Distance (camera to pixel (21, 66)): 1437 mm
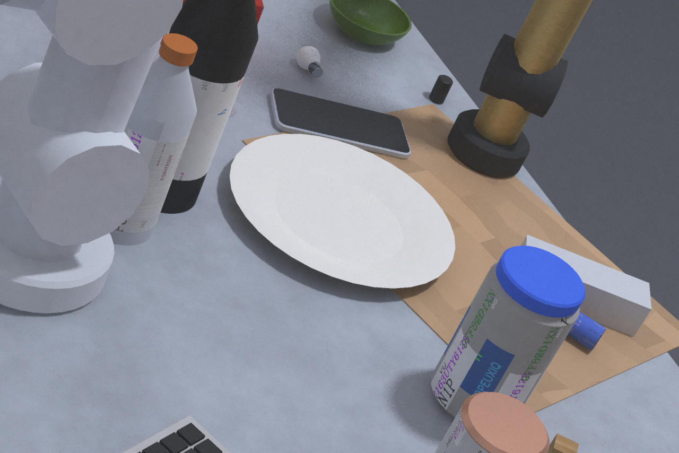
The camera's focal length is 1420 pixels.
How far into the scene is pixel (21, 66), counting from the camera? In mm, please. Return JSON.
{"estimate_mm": 1437}
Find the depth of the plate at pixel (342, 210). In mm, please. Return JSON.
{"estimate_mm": 1432}
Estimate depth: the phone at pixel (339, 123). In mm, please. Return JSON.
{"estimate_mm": 1558}
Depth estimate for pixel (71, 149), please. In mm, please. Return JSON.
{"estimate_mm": 1076}
